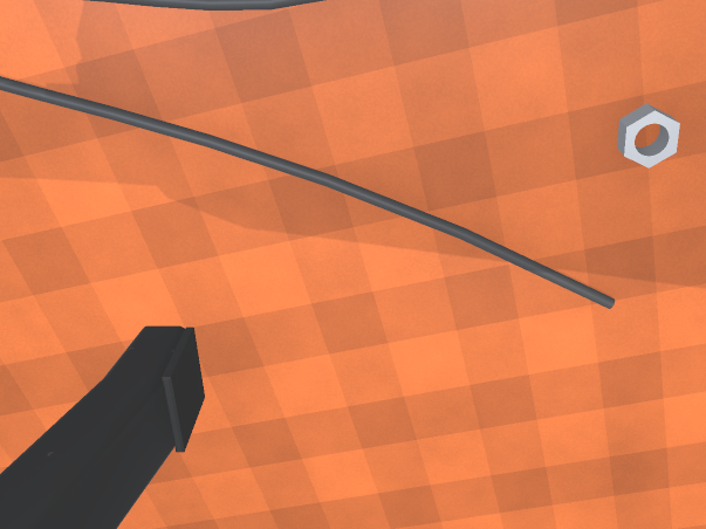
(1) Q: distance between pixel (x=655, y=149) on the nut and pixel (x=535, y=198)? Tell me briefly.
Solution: roughly 4 cm
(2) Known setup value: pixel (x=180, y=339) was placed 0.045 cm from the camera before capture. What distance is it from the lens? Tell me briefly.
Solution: It looks closer to 12.9 cm, so I'd double-check that 0.045 cm.
